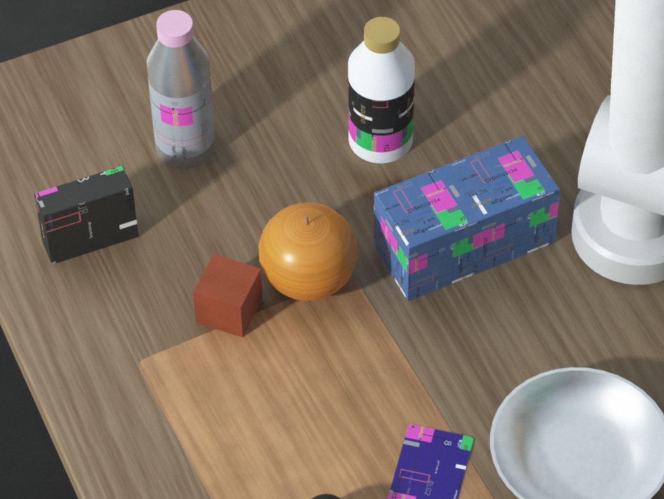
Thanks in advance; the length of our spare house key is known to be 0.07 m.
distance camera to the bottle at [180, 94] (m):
2.07
